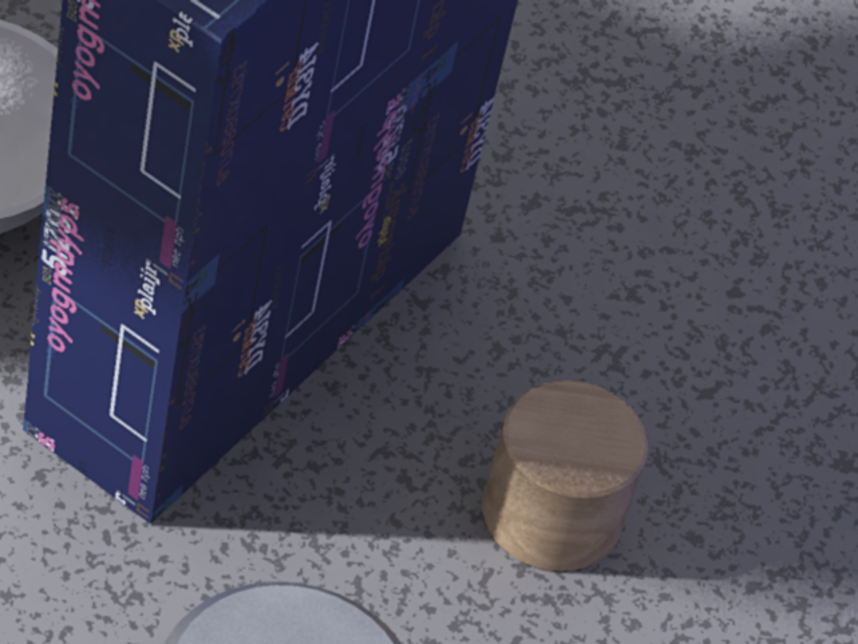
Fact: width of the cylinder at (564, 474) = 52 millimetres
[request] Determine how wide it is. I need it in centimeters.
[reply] 5.2 centimeters
